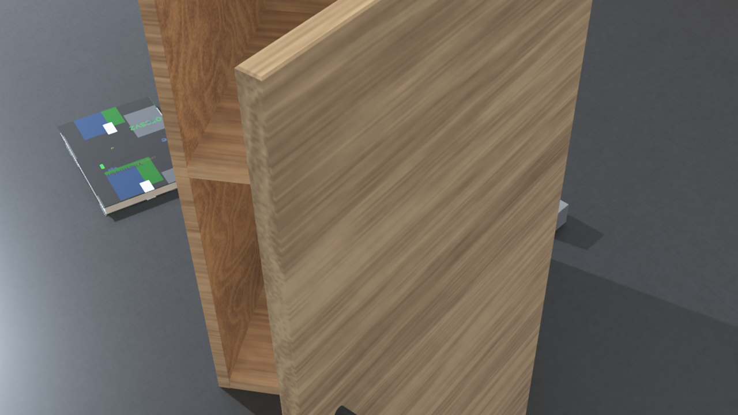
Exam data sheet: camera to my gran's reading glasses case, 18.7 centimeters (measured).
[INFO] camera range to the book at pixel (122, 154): 117.9 centimeters
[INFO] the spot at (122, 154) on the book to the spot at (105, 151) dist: 2.4 centimeters
